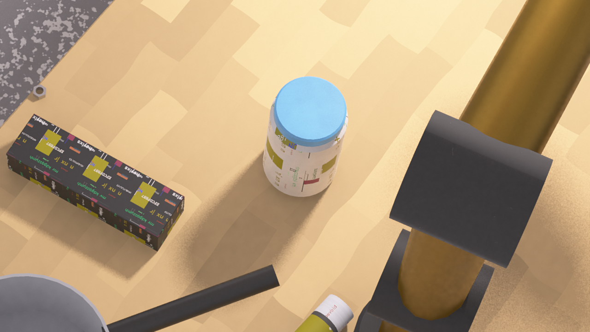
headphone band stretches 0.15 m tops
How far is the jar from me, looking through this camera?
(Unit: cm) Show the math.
True size ≈ 7.5 cm
Endpoints: (267, 130), (342, 142)
Apparent size = √((342 − 267)² + (142 − 130)²) = 76 px
Focal length ≈ 1910 px
Distance = focal length × true size ÷ apparent size = 1910 × 7.5 ÷ 76 = 188.5 cm
